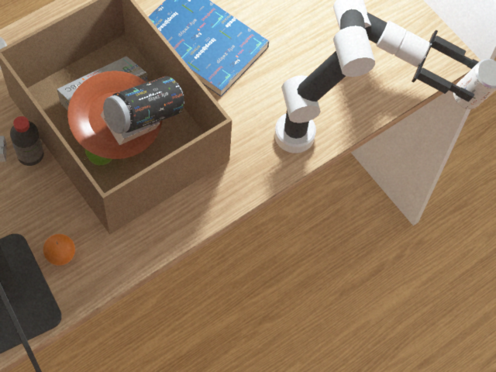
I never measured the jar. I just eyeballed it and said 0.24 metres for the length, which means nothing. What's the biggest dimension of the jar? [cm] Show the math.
Depth ≈ 204.7 cm
Opposite edges: (105, 118), (182, 91)
Span in the image = √((182 - 105)² + (118 - 91)²) = 82 px
Focal length ≈ 1030 px
Actual span = depth × span in the image / focal length = 204.7 × 82 / 1030 = 16.3 cm
